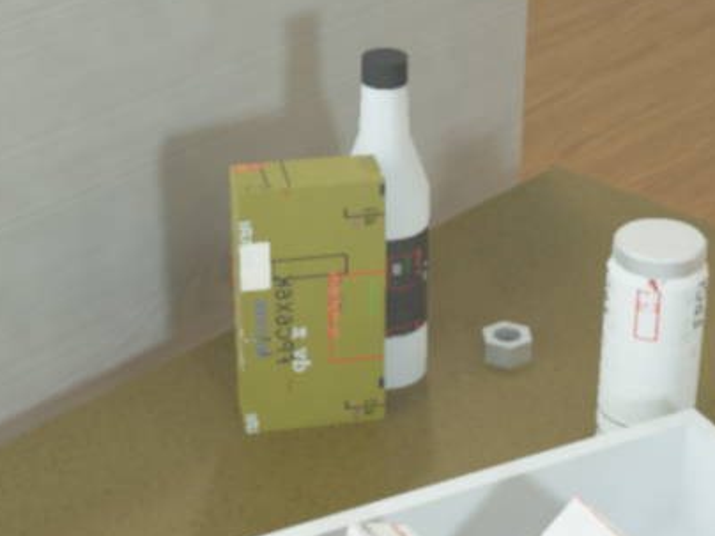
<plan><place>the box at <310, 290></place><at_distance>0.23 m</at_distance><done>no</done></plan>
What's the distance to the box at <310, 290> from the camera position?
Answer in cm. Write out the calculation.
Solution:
Physical size ≈ 9.6 cm
Opposite edges: (236, 296), (385, 290)
Apparent size = √((385 - 236)² + (296 - 290)²) = 149 px
Focal length ≈ 2020 px
Distance = focal length · physical size / apparent size = 2020 · 9.6 / 149 = 130.1 cm
